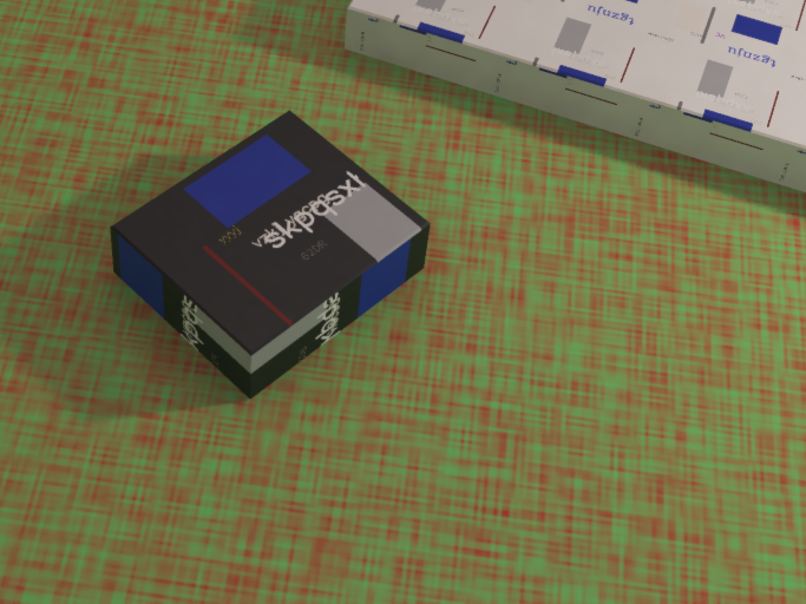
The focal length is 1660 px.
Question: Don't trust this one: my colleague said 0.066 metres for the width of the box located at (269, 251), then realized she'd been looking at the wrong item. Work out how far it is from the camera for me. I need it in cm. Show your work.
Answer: Actual size ~ 8.4 cm
Edges: (168, 322), (365, 172)
Apparent size = sqrt((365 - 168)**2 + (322 - 172)**2) = 248 px
Depth = focal length * actual size / apparent size = 1660 * 8.4 / 248 = 56.2 cm
